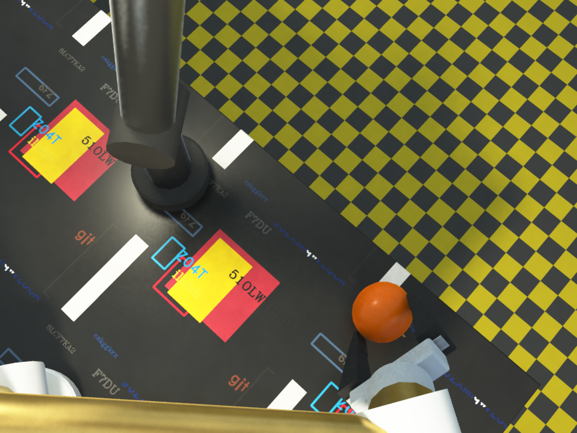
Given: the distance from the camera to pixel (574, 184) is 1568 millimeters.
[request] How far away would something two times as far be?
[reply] 3136 millimeters.
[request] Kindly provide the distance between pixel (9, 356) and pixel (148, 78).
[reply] 407 millimeters.
